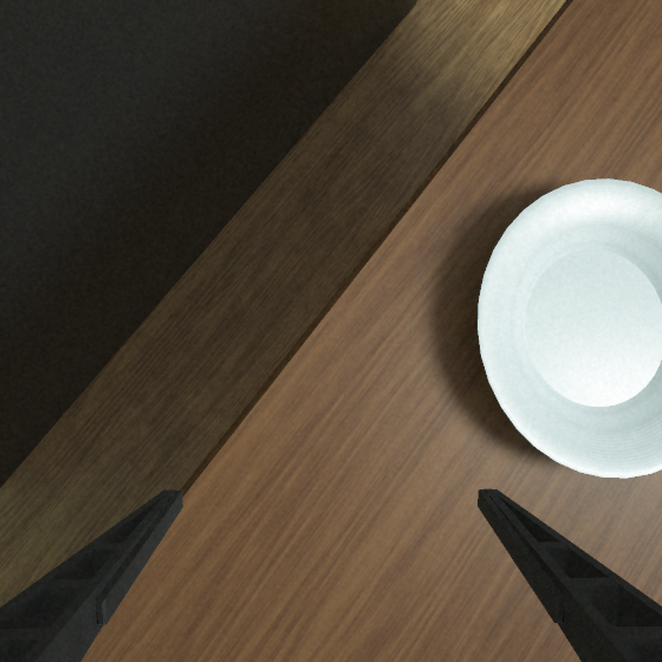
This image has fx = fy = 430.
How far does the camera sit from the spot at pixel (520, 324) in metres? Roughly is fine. Approximately 0.21 m.
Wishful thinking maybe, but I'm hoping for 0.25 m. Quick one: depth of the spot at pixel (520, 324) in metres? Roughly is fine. Approximately 0.21 m.
